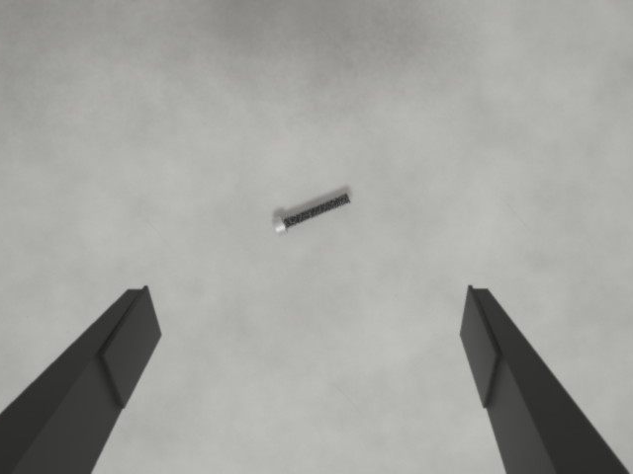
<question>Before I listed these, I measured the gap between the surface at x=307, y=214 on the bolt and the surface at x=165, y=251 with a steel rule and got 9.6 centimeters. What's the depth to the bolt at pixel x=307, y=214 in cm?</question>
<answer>28.5</answer>
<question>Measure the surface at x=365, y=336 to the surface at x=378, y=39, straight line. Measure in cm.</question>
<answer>19.8</answer>
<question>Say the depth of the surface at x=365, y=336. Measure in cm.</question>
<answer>29.7</answer>
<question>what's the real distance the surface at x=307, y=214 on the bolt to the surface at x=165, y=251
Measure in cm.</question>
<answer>9.6</answer>
